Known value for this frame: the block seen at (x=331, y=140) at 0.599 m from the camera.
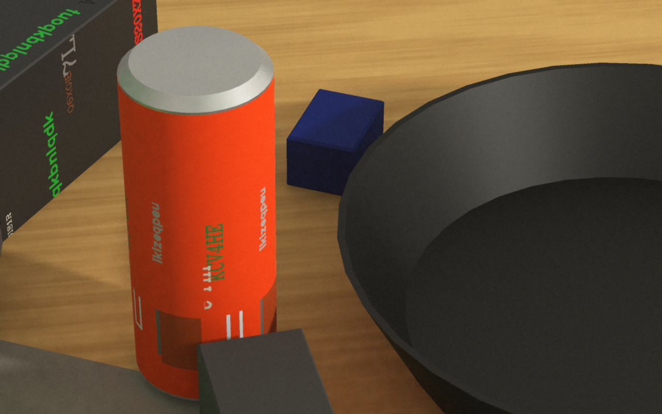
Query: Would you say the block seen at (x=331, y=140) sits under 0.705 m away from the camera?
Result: yes
